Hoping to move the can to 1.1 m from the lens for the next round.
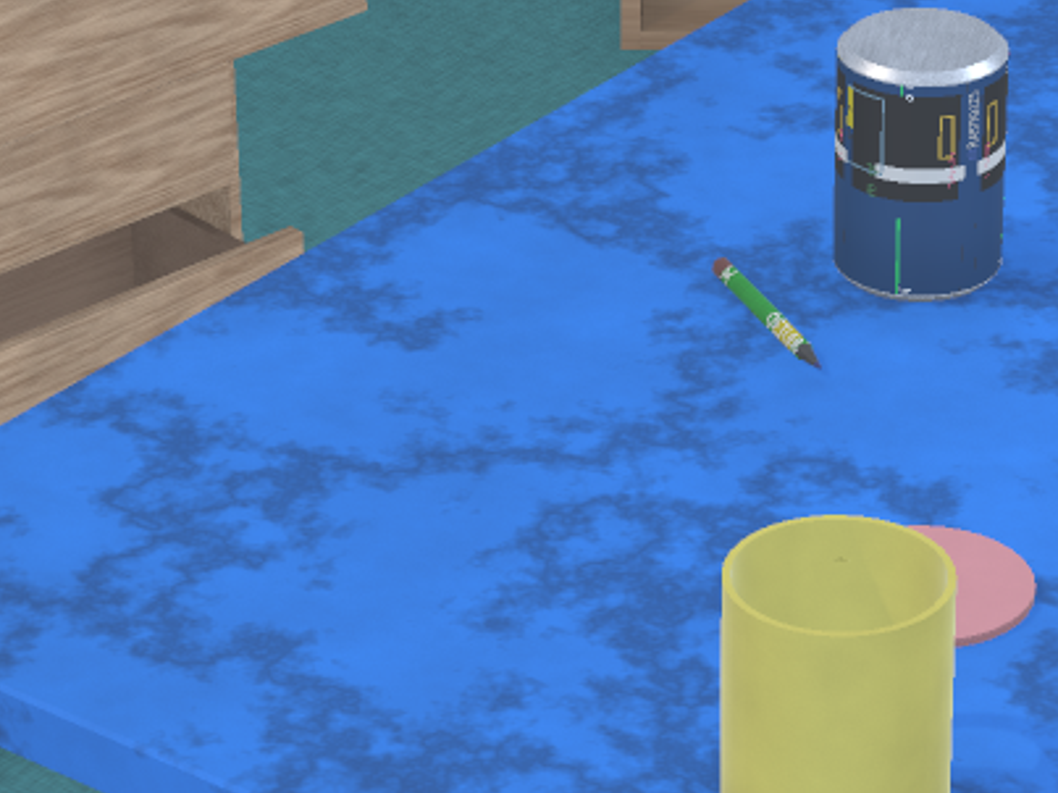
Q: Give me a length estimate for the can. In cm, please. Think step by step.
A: Depth ~ 214.0 cm
Edges: (917, 300), (922, 9)
Span in the image = sqrt((922 - 917)**2 + (300 - 9)**2) = 291 px
Focal length ~ 4940 px
True span = depth * span in the image / focal length = 214.0 * 291 / 4940 = 12.6 cm
